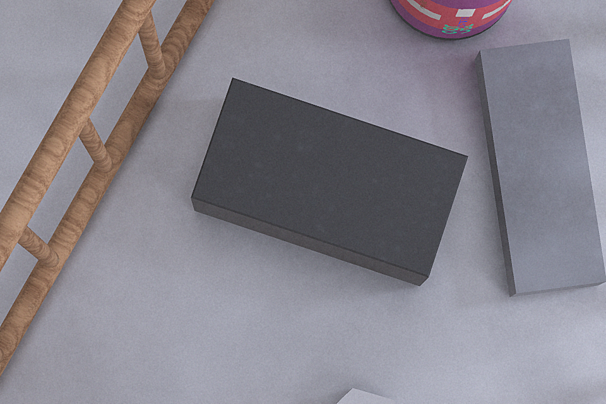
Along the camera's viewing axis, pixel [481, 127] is 83 cm out.
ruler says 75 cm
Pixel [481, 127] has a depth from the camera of 75 cm.
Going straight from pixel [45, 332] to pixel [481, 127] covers 19 cm.
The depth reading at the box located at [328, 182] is 70 cm.
